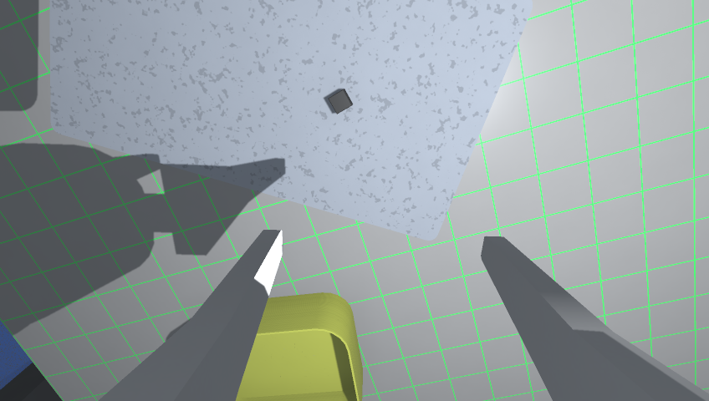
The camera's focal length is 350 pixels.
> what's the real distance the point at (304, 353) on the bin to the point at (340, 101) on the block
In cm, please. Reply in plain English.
I'd say 35 centimeters.
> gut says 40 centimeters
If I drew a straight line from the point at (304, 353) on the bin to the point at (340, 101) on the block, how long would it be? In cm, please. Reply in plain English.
I get 35 centimeters.
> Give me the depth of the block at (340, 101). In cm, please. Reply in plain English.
36.3 centimeters.
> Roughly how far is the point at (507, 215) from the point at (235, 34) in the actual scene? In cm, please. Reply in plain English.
Estimated: 36.1 centimeters.
